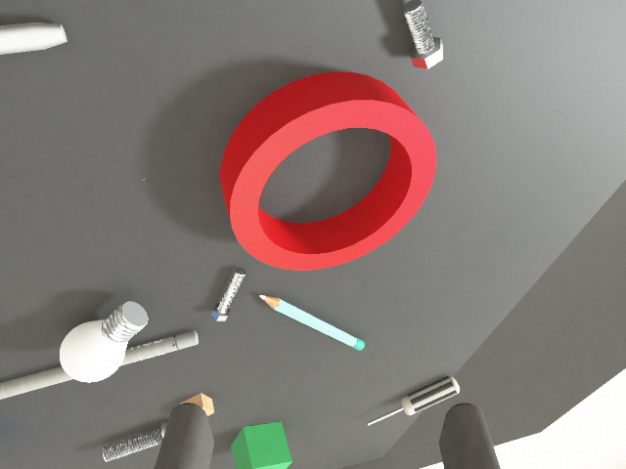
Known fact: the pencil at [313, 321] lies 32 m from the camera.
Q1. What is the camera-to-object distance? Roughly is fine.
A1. 32 m can't be right. It looks like about 32 centimetres.

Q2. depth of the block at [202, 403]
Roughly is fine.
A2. approx. 35 centimetres

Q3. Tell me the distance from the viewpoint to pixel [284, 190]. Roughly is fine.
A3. approx. 23 centimetres

